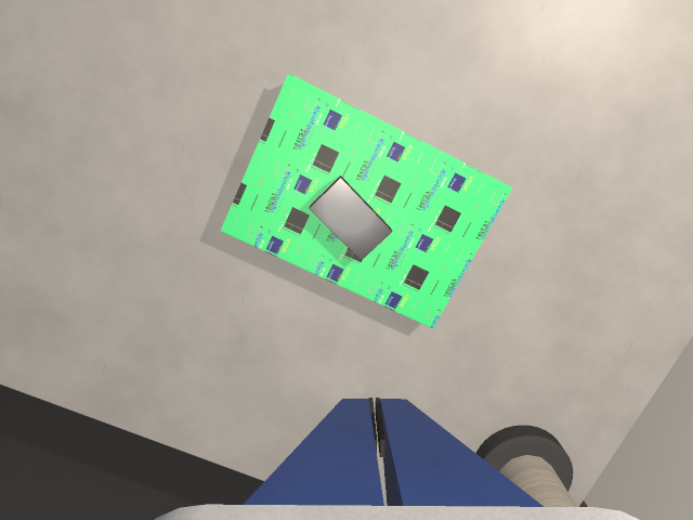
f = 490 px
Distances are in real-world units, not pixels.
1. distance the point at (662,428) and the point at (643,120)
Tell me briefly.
It comes to 46.9 cm.
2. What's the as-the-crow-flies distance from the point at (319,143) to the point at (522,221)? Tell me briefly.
They're about 18.3 cm apart.
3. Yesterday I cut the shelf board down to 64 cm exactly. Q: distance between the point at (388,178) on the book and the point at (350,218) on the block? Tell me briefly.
Roughly 4.4 cm in a straight line.
